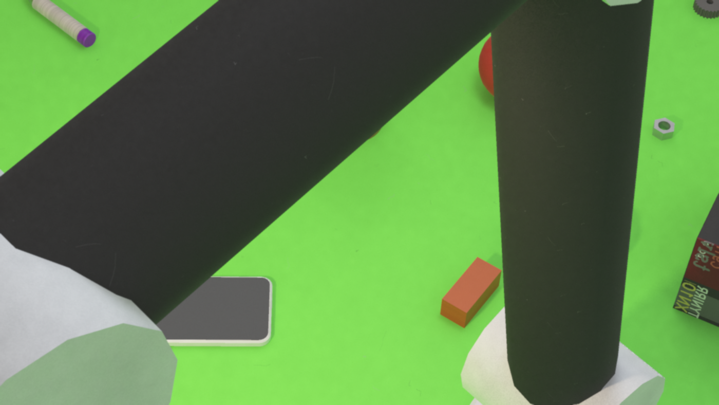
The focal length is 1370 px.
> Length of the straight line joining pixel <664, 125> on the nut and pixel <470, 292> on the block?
30 cm
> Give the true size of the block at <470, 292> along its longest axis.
6 cm
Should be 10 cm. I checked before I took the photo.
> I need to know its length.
10 cm
